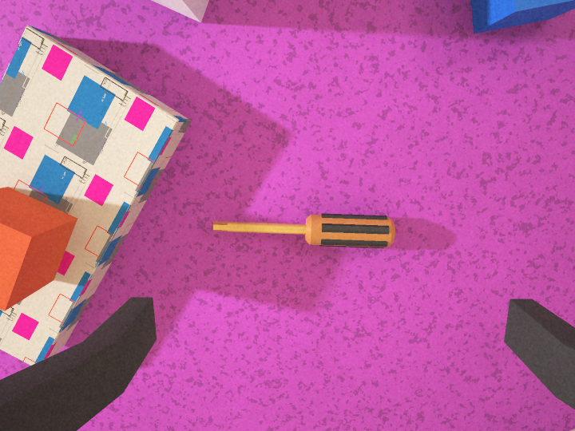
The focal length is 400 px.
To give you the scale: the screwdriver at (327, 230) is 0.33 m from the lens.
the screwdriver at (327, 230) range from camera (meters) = 0.33
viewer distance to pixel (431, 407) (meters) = 0.394
